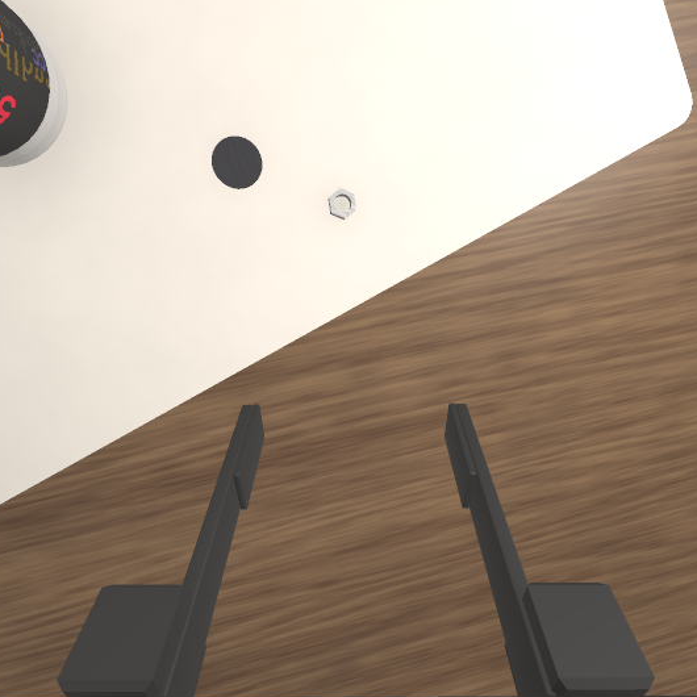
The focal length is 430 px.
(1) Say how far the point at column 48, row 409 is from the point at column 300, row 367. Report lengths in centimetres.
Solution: 13.2 cm
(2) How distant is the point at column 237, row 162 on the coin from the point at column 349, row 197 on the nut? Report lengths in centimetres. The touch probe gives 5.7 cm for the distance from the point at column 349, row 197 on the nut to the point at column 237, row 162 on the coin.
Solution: 5.7 cm
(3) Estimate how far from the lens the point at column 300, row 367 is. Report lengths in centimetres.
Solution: 24 cm
